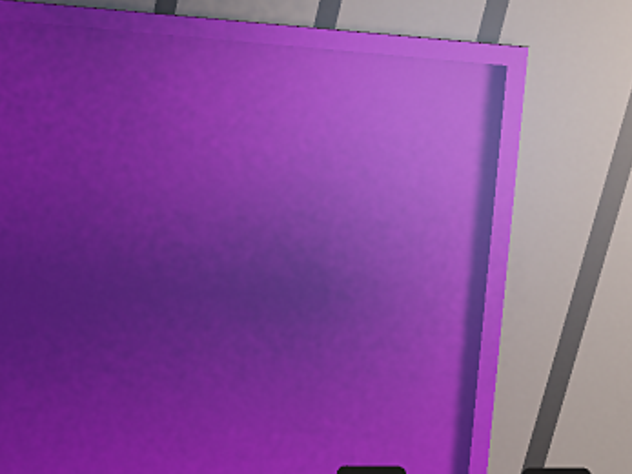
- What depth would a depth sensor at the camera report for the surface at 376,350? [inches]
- 11.1 in
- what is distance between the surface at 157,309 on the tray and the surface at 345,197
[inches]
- 2.4 in
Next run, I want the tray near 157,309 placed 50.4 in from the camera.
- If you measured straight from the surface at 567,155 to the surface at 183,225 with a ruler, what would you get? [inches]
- 4 in
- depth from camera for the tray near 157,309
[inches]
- 11.5 in
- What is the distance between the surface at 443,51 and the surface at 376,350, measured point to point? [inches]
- 3.3 in
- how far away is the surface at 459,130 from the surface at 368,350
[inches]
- 2.5 in
